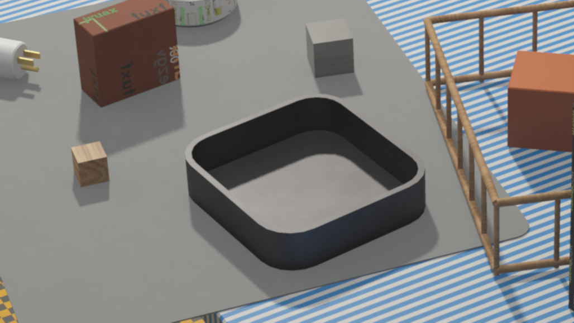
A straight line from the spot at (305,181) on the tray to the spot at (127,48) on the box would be 0.22 m long.
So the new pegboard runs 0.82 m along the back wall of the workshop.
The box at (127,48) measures 0.09 m across.
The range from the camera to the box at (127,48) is 2.05 m.
